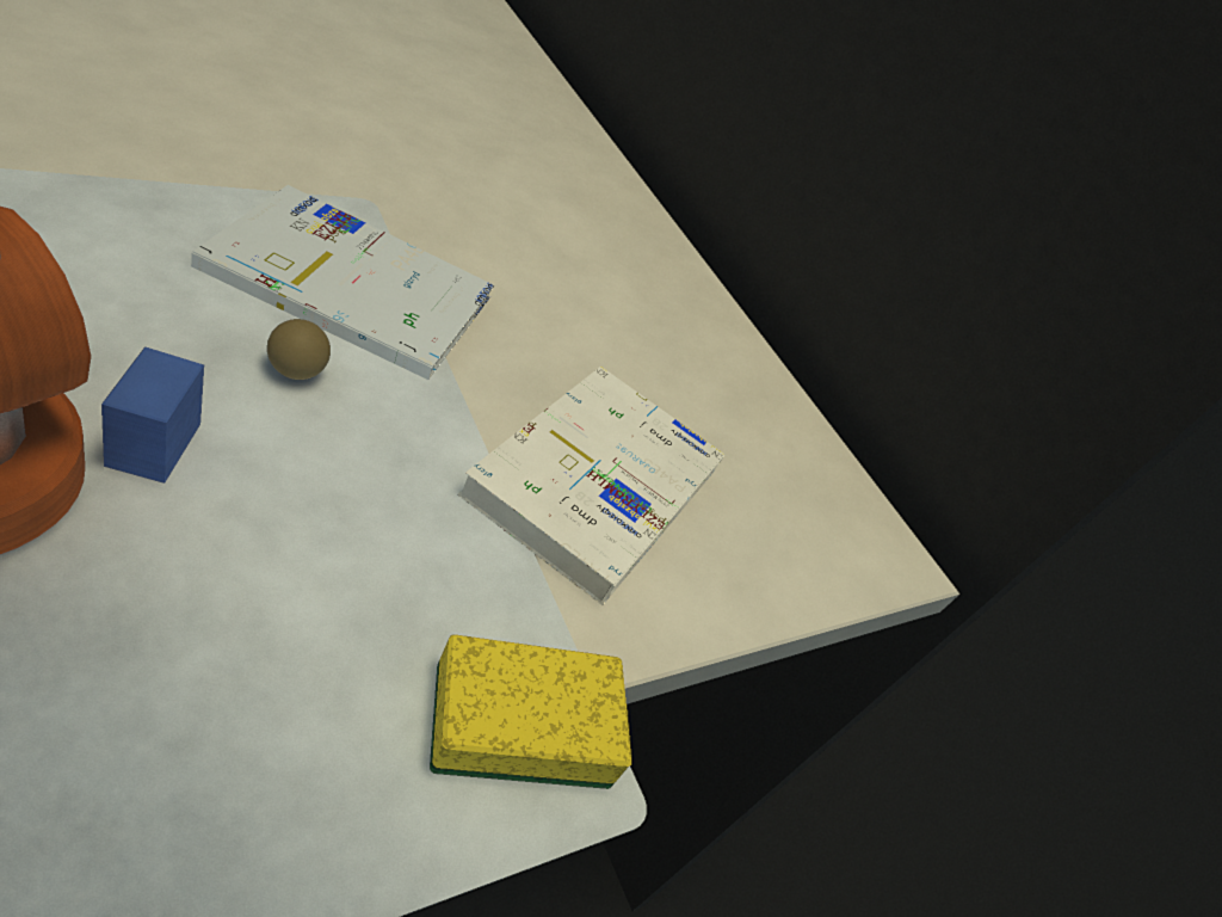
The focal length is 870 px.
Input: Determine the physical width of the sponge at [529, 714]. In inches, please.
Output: Roughly 2.7 in
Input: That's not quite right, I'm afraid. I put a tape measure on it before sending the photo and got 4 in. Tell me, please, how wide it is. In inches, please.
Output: 4 in
